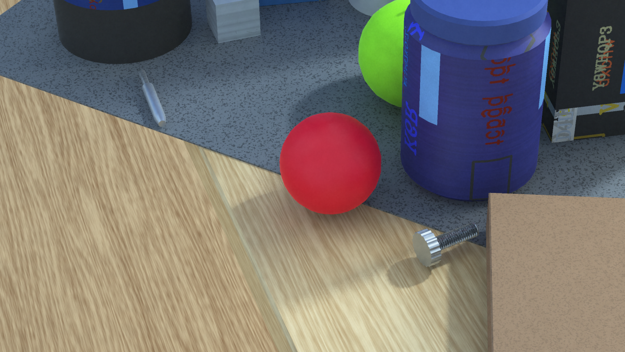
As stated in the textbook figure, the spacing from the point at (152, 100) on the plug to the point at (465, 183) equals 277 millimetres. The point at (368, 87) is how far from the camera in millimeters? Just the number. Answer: 1146
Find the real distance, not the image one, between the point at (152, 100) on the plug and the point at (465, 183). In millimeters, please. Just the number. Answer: 277
